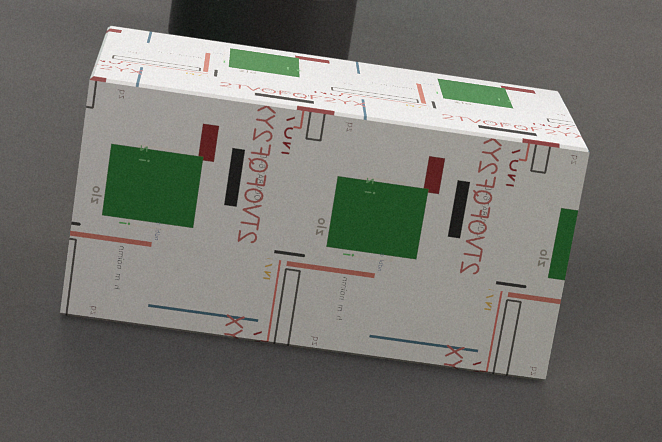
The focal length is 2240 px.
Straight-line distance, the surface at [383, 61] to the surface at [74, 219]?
0.377 m
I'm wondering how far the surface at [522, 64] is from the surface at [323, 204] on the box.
0.412 m
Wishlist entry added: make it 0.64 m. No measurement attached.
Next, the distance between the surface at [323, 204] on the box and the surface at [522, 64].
0.412 m
